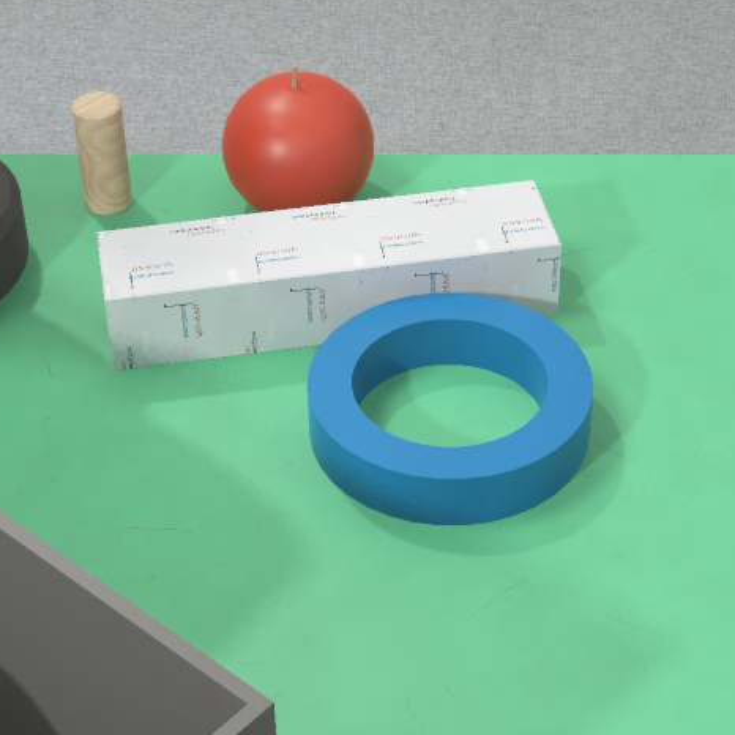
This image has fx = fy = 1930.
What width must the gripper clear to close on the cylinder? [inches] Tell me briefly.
Maybe 0.8 inches.

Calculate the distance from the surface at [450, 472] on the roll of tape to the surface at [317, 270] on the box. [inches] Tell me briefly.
About 4.6 inches apart.

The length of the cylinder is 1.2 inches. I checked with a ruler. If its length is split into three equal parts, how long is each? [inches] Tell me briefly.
That comes to 0.4 inches.

